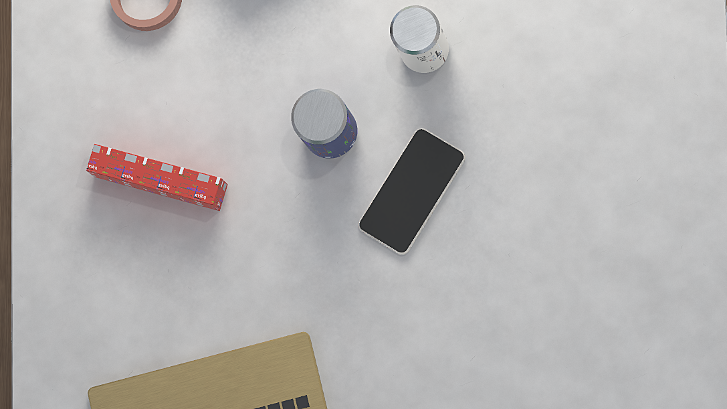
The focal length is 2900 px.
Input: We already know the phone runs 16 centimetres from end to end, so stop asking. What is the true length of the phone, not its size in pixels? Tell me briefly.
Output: From what you told me, 16 centimetres.
